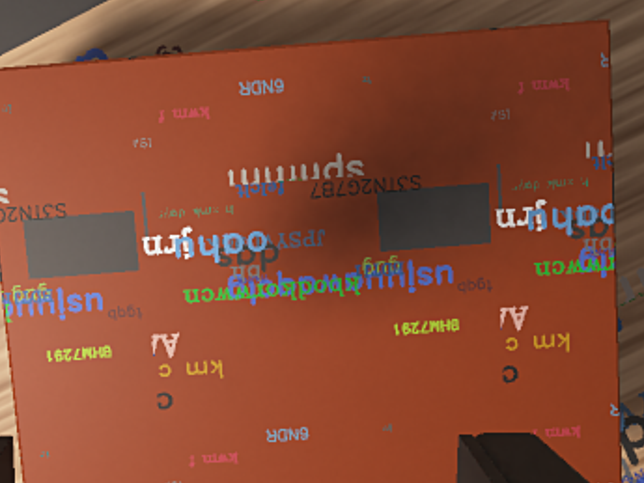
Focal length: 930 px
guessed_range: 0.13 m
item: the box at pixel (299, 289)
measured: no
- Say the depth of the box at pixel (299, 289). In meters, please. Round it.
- 0.23 m.
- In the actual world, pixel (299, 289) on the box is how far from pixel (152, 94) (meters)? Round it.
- They're about 0.06 m apart.
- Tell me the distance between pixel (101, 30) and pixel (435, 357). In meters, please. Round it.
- Estimated: 0.14 m.
